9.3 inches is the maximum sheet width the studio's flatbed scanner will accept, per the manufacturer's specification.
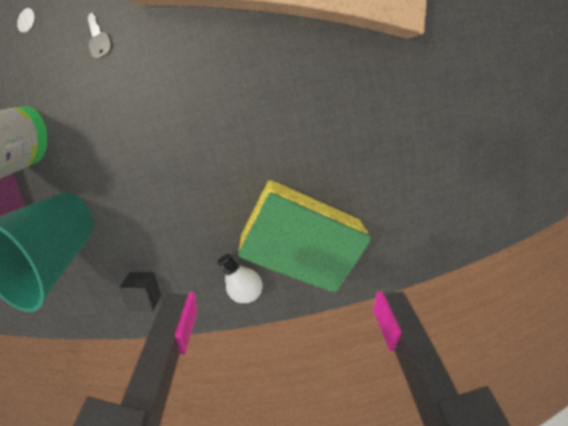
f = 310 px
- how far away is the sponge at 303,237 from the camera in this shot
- About 9 inches.
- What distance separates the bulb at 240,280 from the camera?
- About 9.9 inches from the camera.
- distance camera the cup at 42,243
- Around 6.7 inches.
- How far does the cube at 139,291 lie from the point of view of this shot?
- Maybe 9.9 inches.
